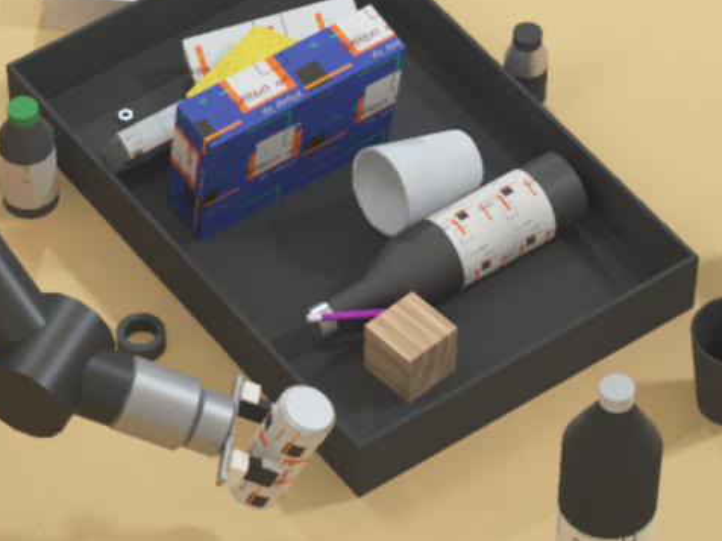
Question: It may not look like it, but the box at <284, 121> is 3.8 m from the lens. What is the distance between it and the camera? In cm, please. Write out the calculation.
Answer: Depth = 380.0 cm, as given
Answer: 380.0 cm
